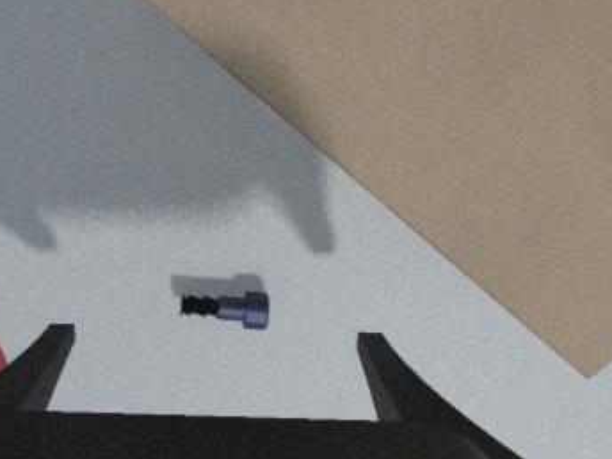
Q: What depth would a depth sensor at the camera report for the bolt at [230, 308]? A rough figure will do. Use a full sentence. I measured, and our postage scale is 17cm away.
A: The depth of the bolt at [230, 308] is 17cm.
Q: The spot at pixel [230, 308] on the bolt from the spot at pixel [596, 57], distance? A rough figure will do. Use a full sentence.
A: Measured in 3D, the distance from the spot at pixel [230, 308] on the bolt to the spot at pixel [596, 57] is 12cm.
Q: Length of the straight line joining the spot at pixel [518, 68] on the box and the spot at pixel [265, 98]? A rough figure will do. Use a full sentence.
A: A straight line from the spot at pixel [518, 68] on the box to the spot at pixel [265, 98] would be 5cm long.
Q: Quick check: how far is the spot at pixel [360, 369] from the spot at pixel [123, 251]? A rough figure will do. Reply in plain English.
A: Straight-line distance, the spot at pixel [360, 369] to the spot at pixel [123, 251]: 10cm.
